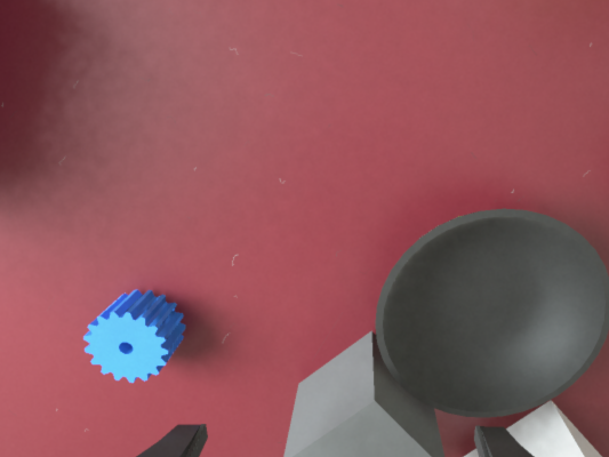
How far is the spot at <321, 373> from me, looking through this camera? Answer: about 208 millimetres
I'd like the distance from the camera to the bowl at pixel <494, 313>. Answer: about 188 millimetres
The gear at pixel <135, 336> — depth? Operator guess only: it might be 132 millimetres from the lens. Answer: about 195 millimetres
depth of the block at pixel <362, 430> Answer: about 165 millimetres
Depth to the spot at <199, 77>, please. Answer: about 175 millimetres
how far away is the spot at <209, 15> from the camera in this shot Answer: about 167 millimetres
